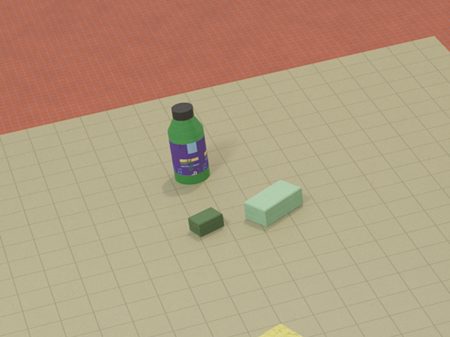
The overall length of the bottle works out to 12 centimetres.
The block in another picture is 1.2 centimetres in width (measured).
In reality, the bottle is 5 centimetres wide.
